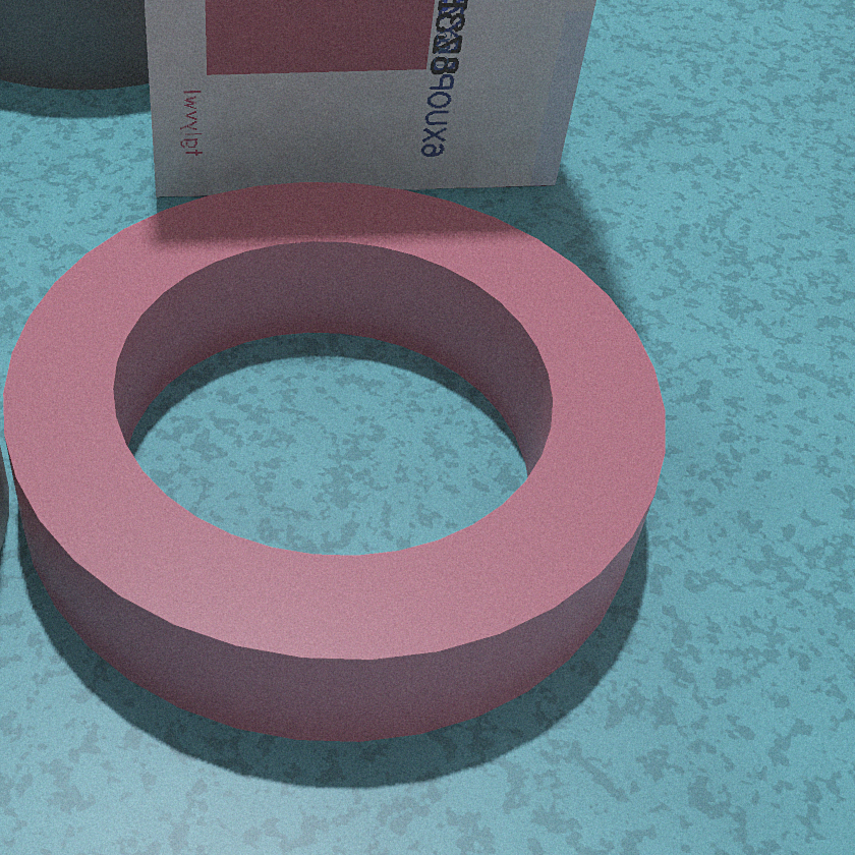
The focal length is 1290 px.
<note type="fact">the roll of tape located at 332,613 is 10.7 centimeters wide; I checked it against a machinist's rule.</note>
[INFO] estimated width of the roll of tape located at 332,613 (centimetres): 10.7
